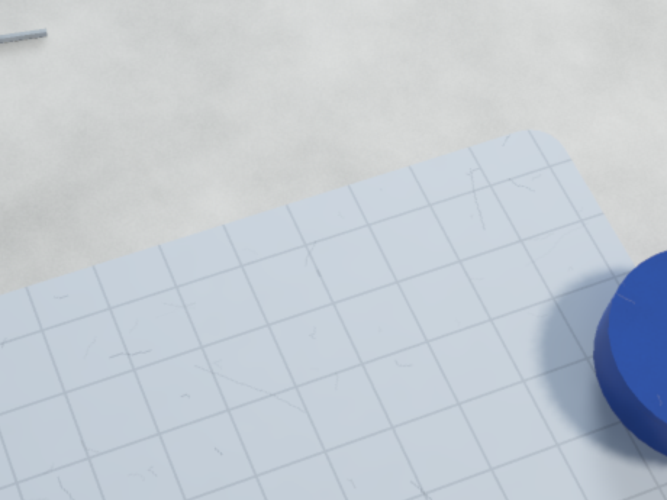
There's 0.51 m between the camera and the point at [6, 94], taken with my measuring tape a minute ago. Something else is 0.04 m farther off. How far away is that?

0.55 m

